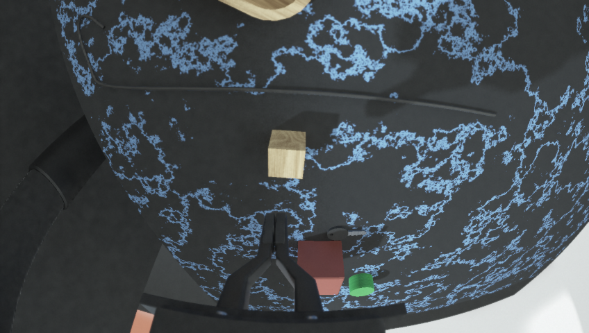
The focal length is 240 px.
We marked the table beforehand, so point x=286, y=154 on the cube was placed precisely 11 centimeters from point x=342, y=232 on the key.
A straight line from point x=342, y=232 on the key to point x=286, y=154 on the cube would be 11 centimeters long.
